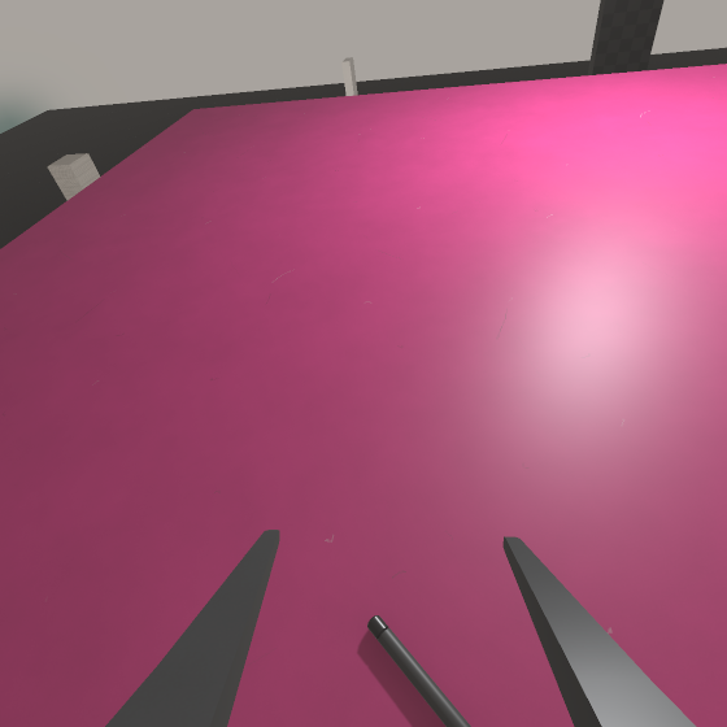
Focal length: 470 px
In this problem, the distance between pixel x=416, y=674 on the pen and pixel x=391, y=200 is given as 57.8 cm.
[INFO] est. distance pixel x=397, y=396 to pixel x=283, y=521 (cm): 13.8
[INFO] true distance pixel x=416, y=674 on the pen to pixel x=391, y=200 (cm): 57.8
